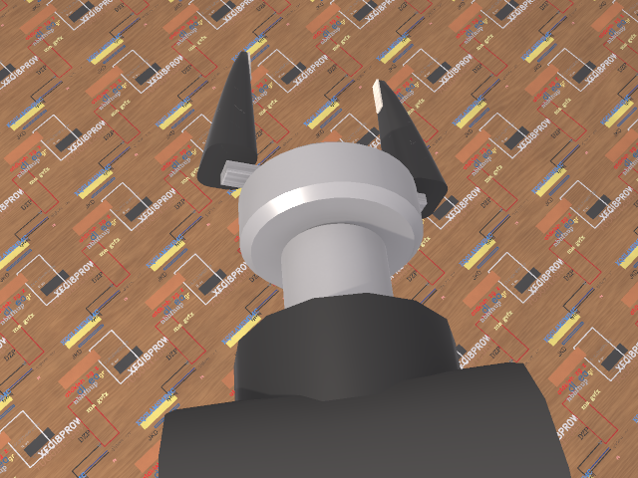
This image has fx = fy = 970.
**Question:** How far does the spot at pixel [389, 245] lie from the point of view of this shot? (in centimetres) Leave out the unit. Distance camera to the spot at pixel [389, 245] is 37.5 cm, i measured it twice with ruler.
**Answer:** 37.5

